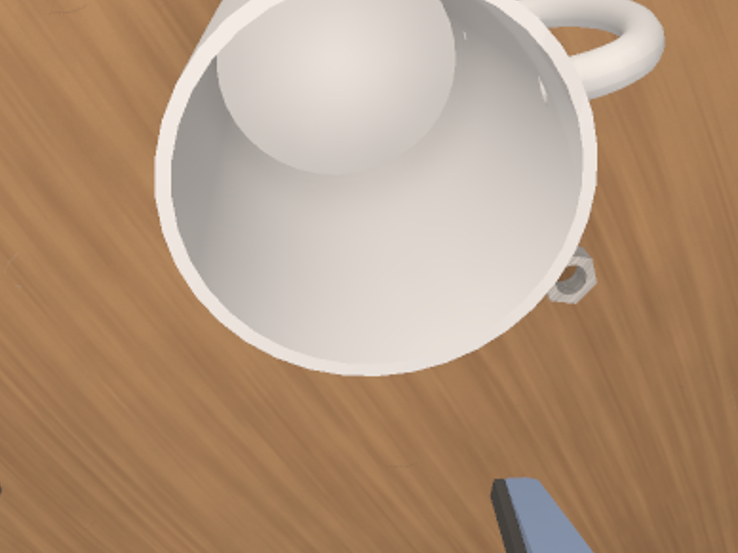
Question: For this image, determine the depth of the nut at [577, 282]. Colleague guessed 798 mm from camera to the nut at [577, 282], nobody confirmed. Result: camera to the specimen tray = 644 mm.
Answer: The camera is 280 mm from the nut at [577, 282].

